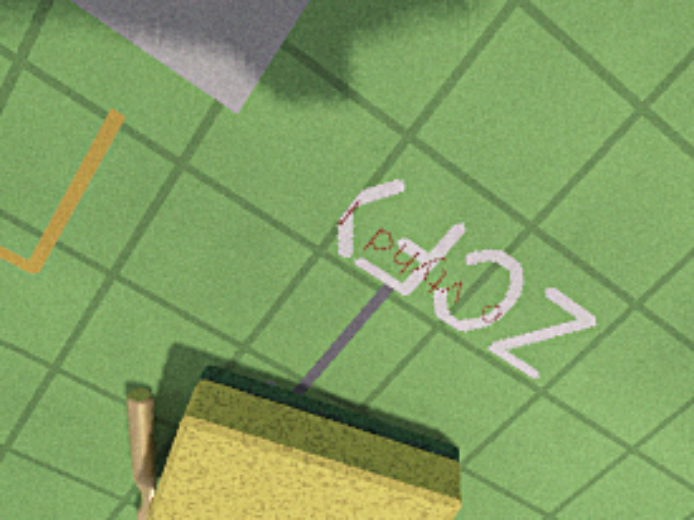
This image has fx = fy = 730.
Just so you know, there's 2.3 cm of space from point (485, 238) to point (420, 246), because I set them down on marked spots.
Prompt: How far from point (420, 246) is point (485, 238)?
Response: 2.3 cm

